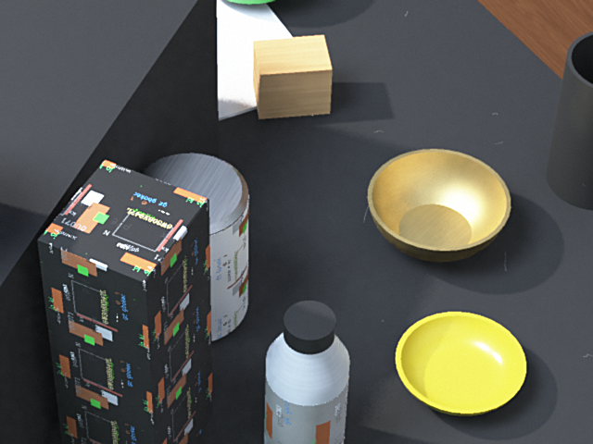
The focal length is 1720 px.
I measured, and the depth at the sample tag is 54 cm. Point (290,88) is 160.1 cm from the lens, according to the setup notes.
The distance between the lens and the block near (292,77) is 159.1 cm.
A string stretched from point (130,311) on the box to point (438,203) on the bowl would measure 45 cm.
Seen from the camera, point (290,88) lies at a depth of 160.1 cm.
